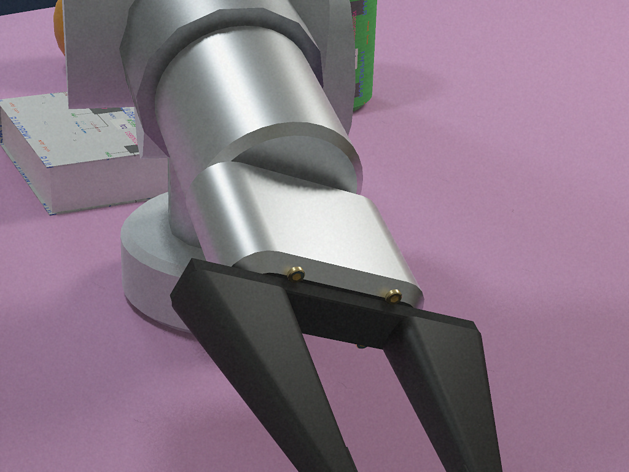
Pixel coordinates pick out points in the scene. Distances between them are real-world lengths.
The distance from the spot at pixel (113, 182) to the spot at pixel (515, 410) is 11 inches.
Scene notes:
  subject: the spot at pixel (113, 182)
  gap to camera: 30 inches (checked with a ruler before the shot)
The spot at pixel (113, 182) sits 30 inches from the camera.
